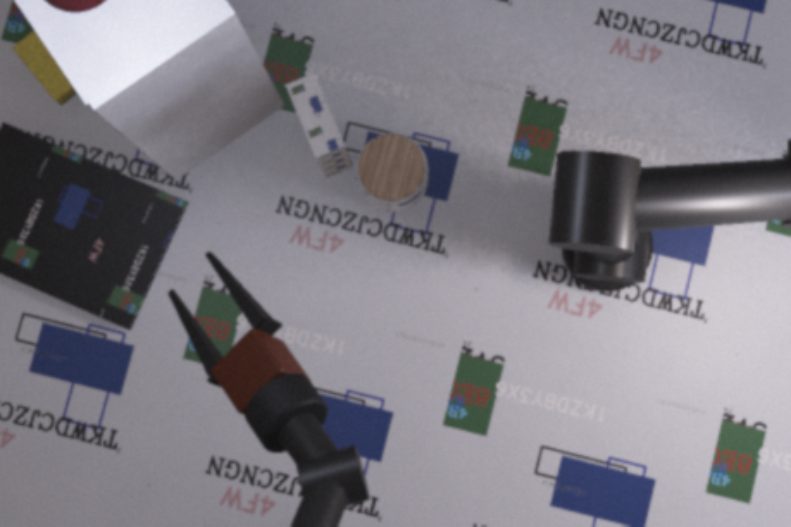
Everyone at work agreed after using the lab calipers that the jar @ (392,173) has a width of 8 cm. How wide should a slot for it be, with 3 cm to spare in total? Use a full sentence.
Going by the figure you gave, it's 11 cm.

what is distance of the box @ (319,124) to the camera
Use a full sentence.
The camera sees the box @ (319,124) at a depth of 207 cm.

